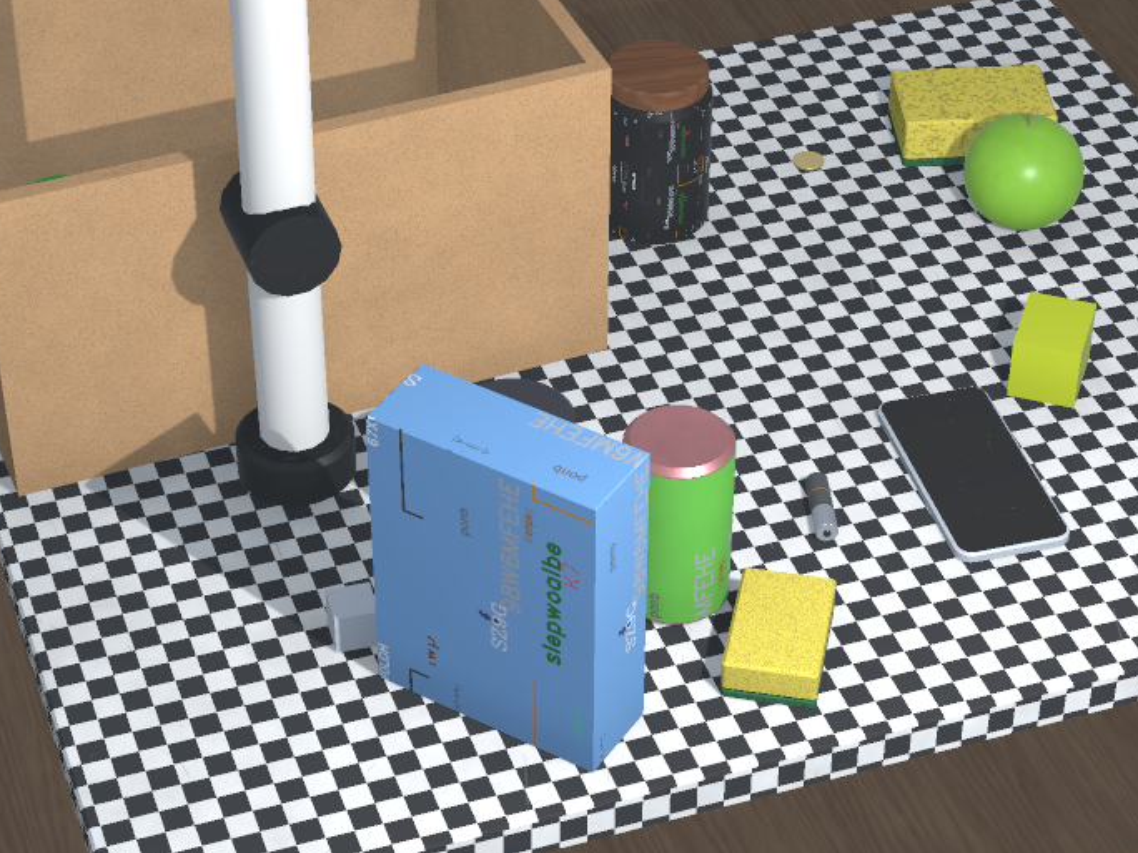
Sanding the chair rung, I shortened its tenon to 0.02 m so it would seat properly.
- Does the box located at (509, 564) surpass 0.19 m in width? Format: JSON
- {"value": false}
